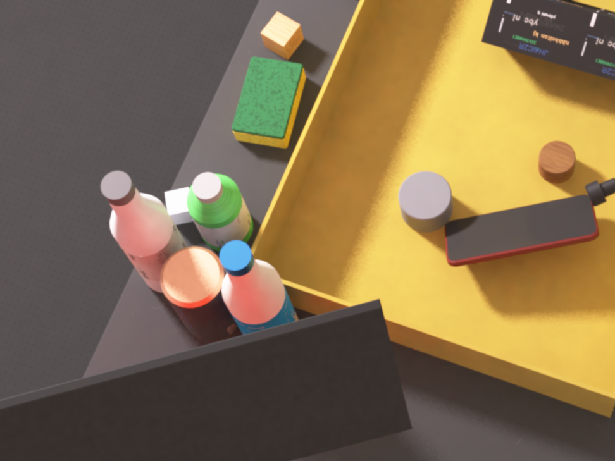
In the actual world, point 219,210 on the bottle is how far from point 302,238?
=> Around 0.12 meters.
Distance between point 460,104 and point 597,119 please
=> It's about 0.15 meters.
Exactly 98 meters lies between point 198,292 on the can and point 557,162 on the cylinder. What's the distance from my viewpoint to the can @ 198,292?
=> Somewhere near 1.43 meters.
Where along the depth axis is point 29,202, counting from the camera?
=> 2.58 meters from the camera.
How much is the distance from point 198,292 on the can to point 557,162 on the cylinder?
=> About 0.41 meters, going by the photo. Is 98 meters a typo?
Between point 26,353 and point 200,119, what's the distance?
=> About 0.52 meters apart.
